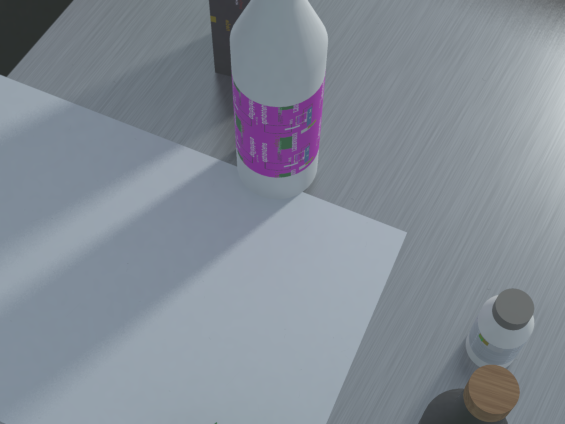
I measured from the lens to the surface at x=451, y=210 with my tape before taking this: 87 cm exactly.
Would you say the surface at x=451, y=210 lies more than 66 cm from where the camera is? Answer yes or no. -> yes
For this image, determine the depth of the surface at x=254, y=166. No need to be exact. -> 83 cm
